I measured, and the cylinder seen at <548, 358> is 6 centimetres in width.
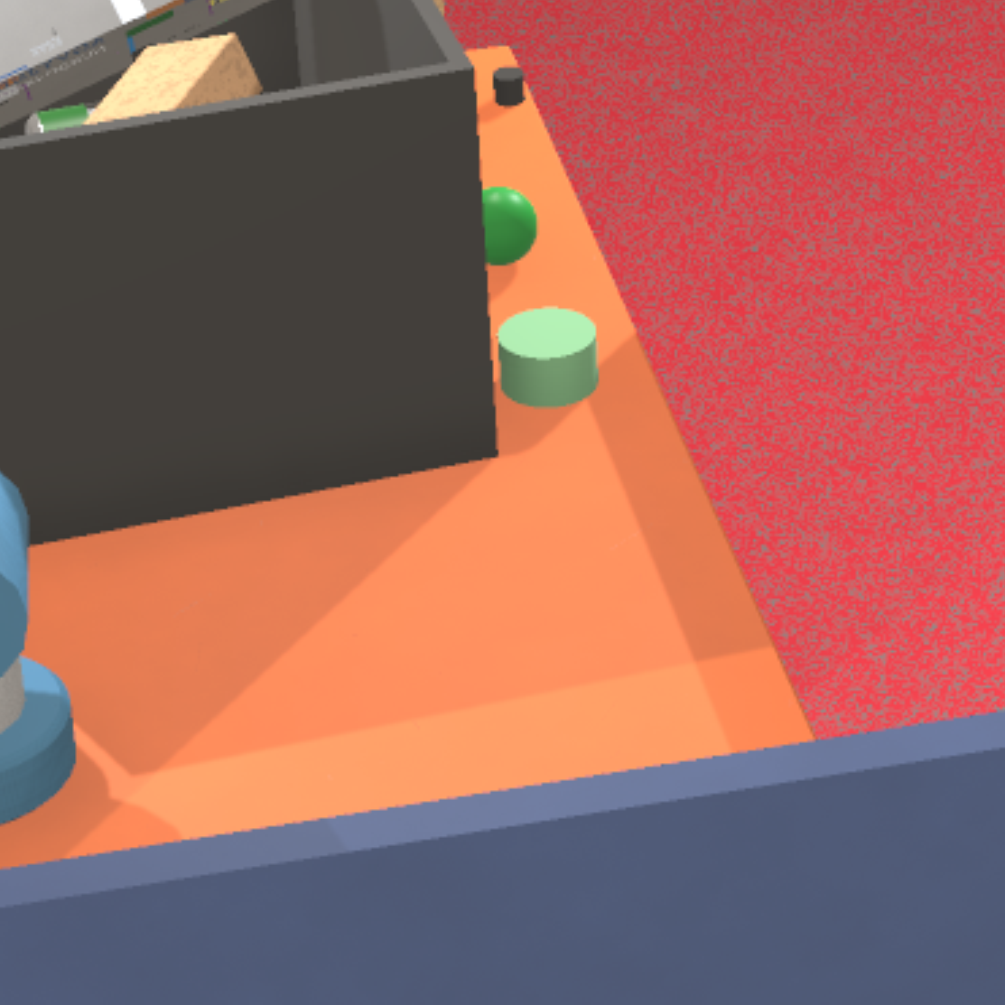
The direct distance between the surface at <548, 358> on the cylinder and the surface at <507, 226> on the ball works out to 17 centimetres.
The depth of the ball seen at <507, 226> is 276 centimetres.
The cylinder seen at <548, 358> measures 6 centimetres across.
